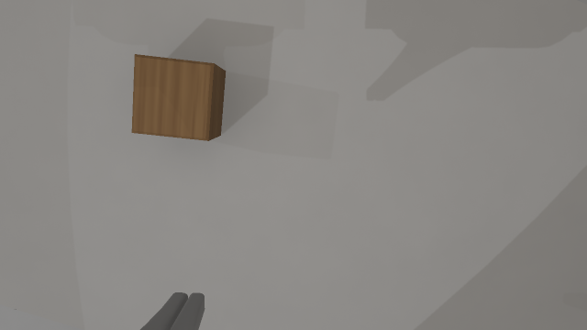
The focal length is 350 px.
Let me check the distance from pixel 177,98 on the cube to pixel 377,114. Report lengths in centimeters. 12.5 cm
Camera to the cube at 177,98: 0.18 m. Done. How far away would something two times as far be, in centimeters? 36 cm
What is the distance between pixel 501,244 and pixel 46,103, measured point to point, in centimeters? 31.3 cm
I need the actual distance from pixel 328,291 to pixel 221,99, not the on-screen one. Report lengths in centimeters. 14.8 cm
